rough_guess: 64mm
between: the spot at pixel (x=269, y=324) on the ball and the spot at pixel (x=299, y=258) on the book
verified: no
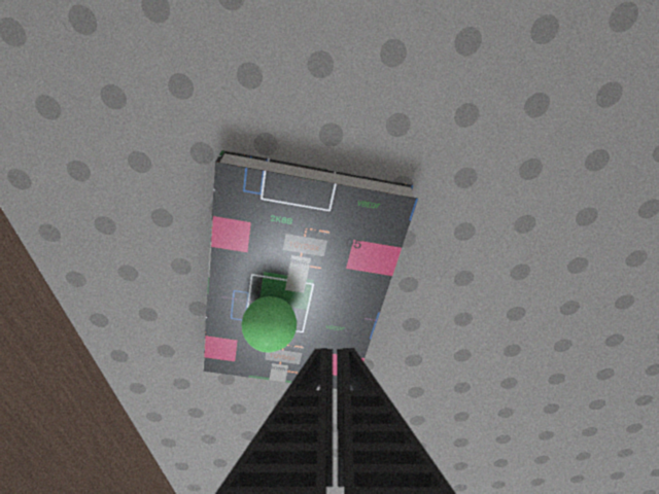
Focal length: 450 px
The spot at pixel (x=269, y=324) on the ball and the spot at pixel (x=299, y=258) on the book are 54mm apart.
